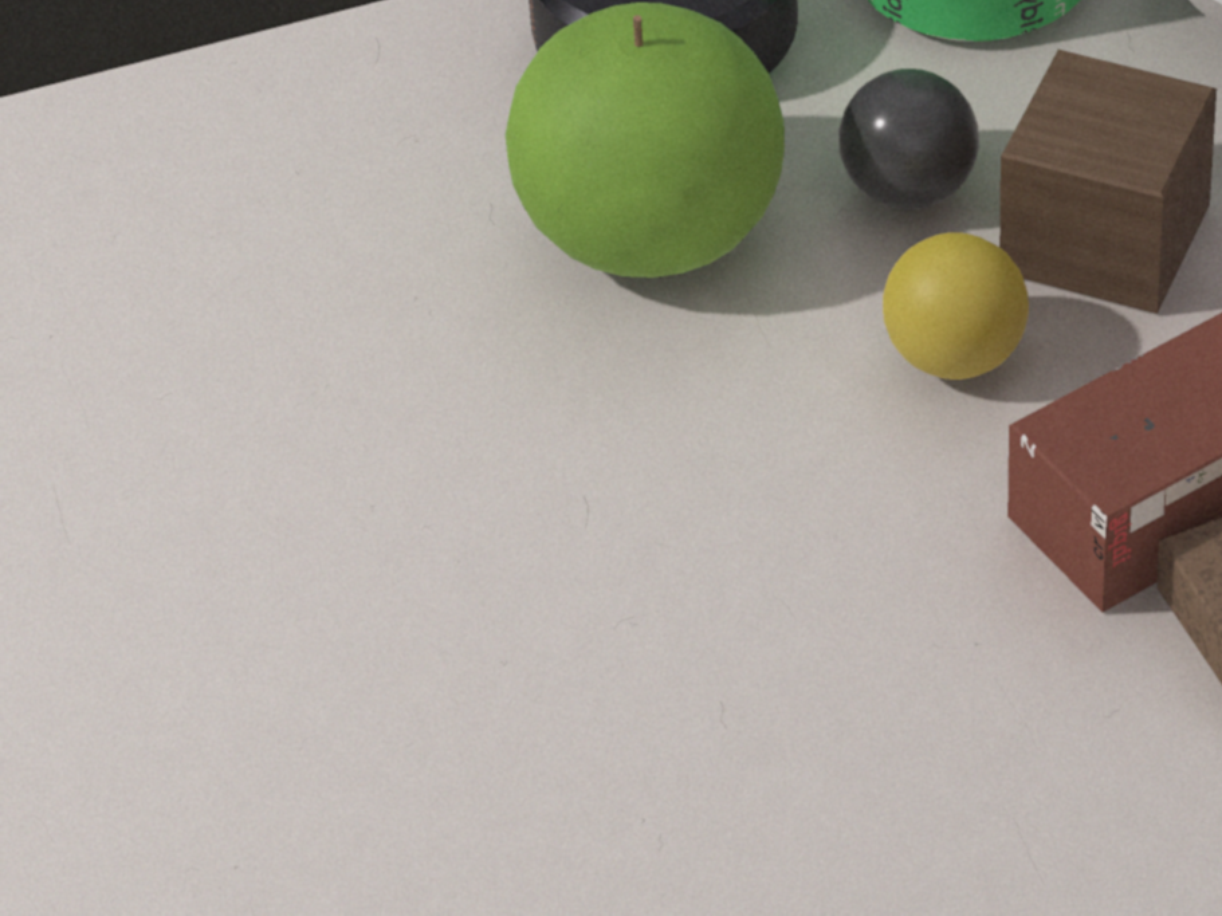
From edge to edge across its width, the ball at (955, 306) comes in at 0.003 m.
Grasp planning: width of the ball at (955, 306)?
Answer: I think there's been a mix-up: it looks like 0.04 m, not 0.003 m.
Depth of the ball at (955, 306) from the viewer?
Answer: 1.24 m
